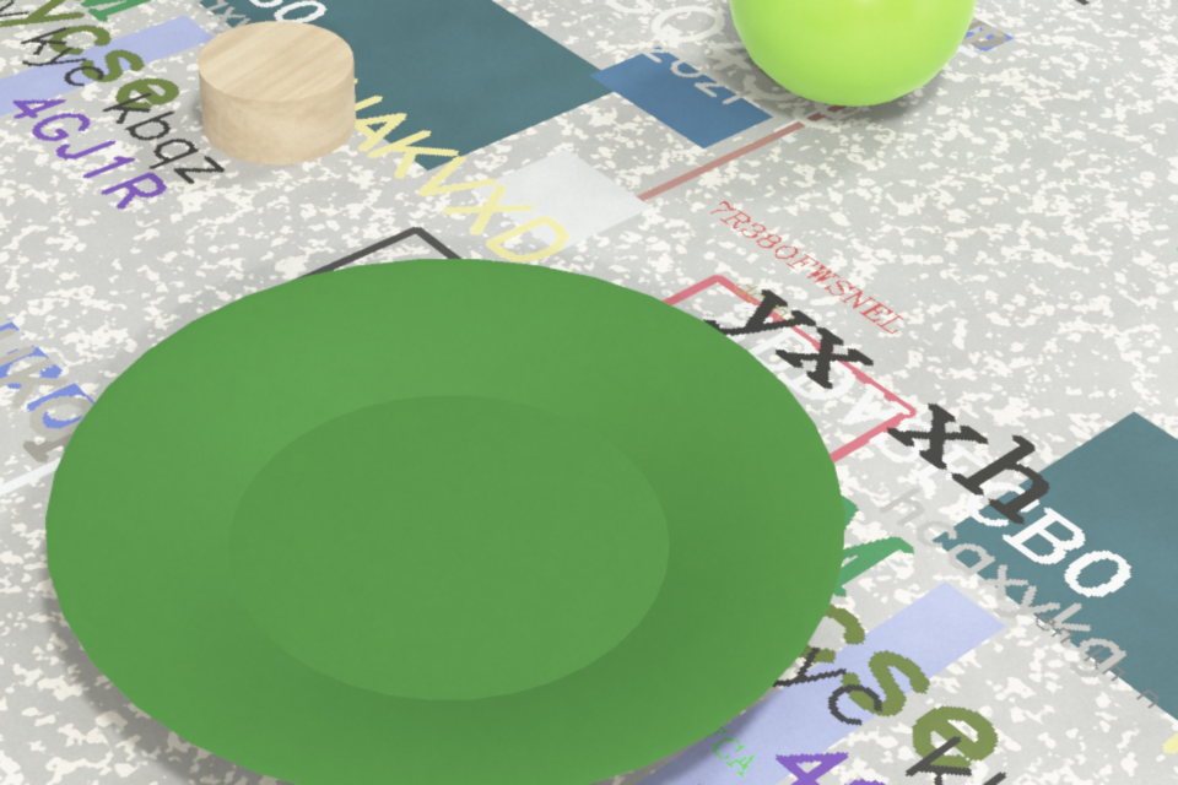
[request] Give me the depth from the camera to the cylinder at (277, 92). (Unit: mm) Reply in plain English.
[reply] Its depth is about 571 mm.
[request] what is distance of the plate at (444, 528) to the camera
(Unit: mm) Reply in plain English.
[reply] 467 mm, roughly.
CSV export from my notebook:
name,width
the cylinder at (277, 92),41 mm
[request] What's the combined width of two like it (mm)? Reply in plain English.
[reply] It works out to 82 mm.
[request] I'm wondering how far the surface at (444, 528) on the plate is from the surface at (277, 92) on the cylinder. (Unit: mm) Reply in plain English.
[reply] Straight line: 159 mm.
